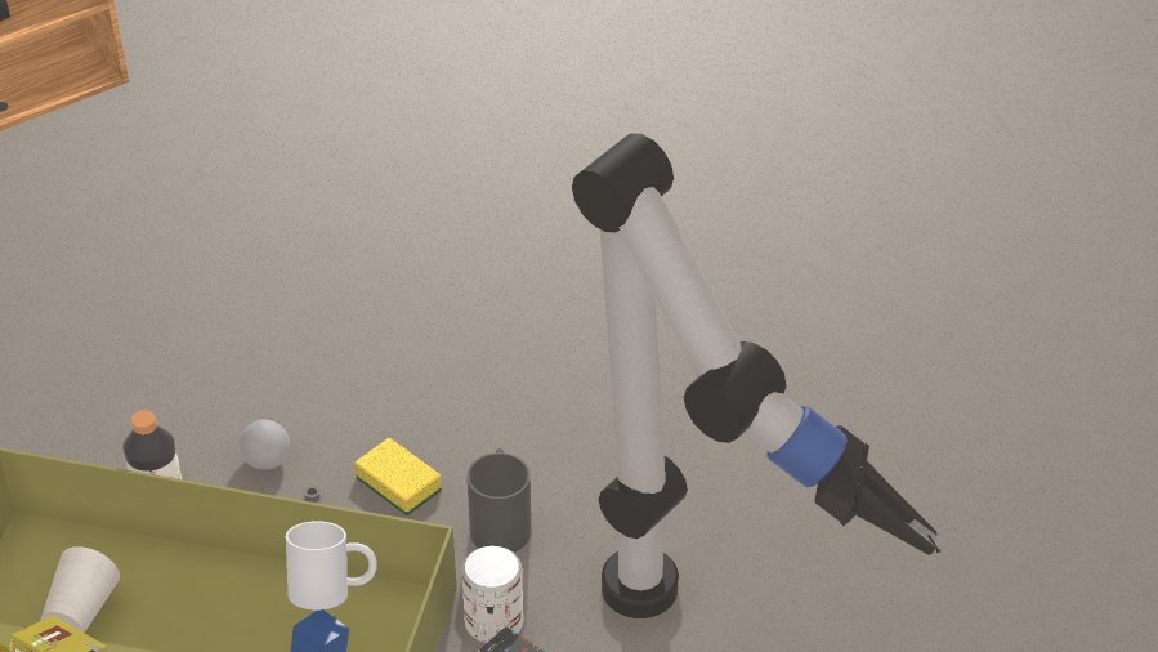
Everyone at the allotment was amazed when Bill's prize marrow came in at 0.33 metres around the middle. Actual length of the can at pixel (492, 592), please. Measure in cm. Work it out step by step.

Depth ~ 277.5 cm
Edge pixels: (490, 546), (495, 634)
Size in pixels = sqrt((495 - 490)**2 + (634 - 546)**2) = 88 px
Focal length ~ 2240 px
Real size = depth * size in pixels / focal length = 277.5 * 88 / 2240 = 10.9 cm
